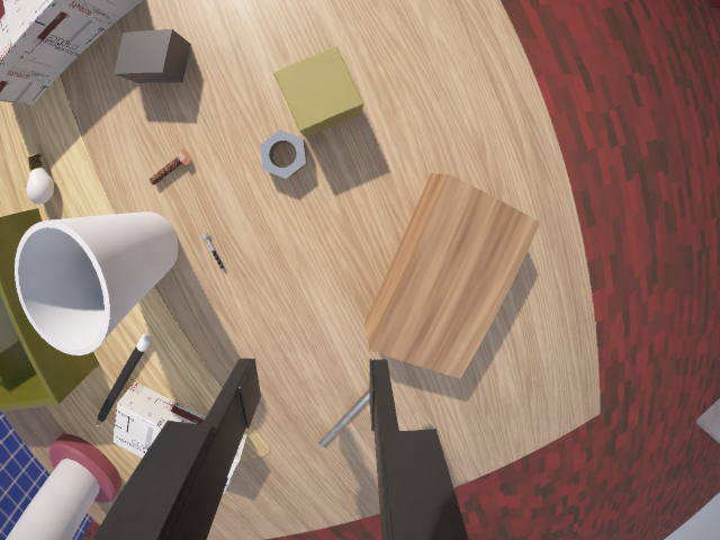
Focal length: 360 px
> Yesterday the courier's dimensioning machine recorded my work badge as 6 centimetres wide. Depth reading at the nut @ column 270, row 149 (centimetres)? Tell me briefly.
20 centimetres or so.
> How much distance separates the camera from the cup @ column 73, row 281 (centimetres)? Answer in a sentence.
I'd say 16 centimetres.
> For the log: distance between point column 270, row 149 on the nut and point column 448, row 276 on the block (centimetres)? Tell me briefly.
Looks like 13 centimetres.
